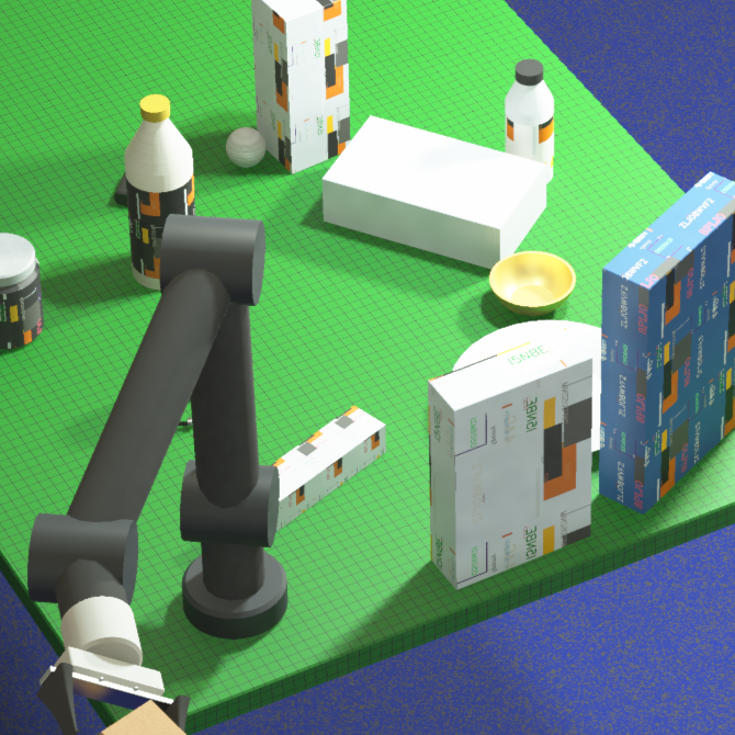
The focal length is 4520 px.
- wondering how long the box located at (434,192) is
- 0.22 m
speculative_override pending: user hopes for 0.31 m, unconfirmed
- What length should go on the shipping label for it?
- 0.22 m
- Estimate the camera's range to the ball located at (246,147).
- 4.81 m
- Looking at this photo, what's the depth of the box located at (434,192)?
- 4.71 m
